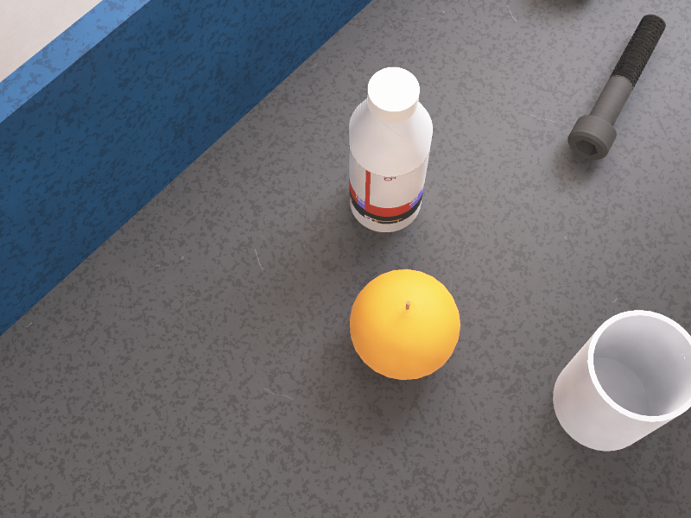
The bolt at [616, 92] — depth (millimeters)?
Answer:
Estimated at 646mm.
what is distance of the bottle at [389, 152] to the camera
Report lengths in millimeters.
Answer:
Its depth is about 532mm.
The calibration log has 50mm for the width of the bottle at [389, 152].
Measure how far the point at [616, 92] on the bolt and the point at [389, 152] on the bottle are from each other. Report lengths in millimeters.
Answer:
Straight line: 215mm.
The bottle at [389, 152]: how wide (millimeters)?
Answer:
50mm, as you mentioned.
